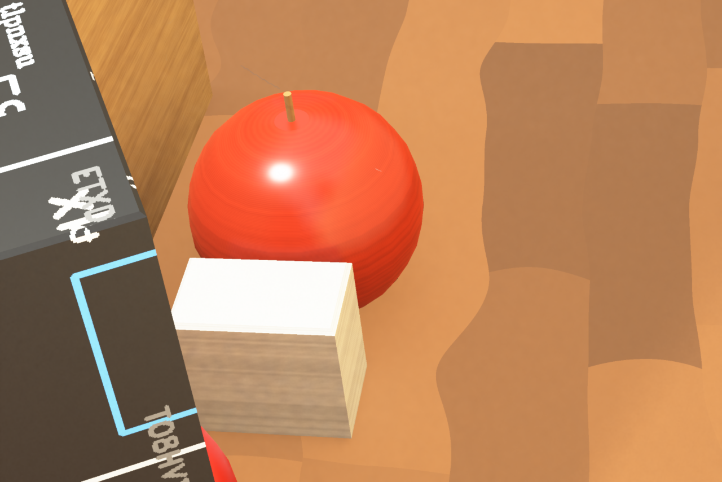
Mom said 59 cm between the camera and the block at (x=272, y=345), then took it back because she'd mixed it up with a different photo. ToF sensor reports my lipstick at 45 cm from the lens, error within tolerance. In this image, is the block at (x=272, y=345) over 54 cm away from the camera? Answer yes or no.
no
